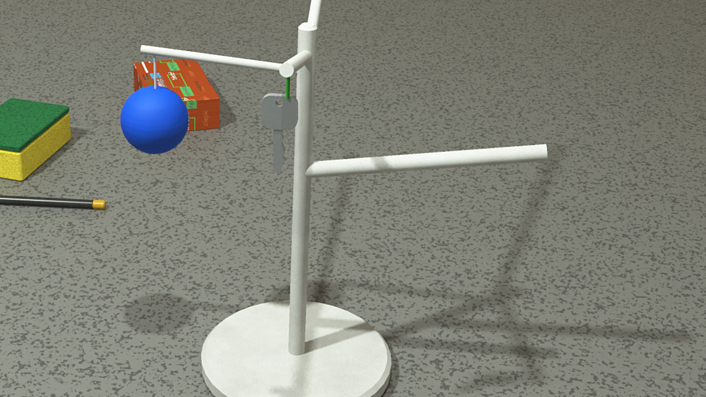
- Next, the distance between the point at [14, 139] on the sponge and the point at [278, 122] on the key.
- That's roughly 477 millimeters.
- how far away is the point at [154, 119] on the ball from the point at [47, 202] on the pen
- 316 millimeters or so.
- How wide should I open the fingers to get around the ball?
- I'd put it at 42 millimeters.
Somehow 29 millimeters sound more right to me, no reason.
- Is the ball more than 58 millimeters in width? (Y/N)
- N.
